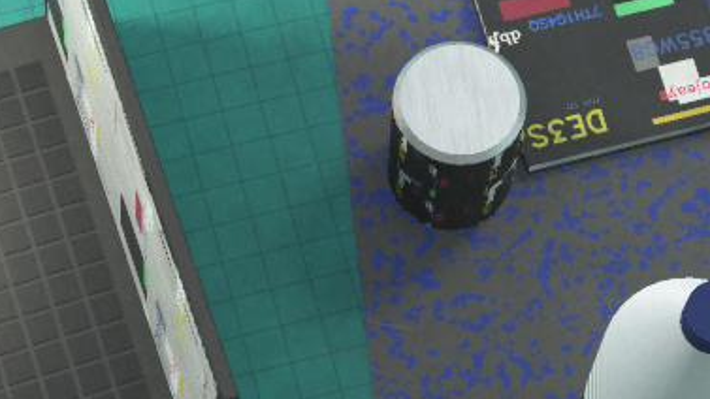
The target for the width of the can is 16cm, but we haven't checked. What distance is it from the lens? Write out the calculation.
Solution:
True size: about 7.1 cm
Opposite edges: (390, 124), (518, 146)
Size in pixels = sqrt((518 - 390)^2 + (146 - 124)^2) = 130 px
Focal length: about 2280 px
Depth = focal length * true size / size in pixels = 2280 * 7.1 / 130 = 124.5 cm
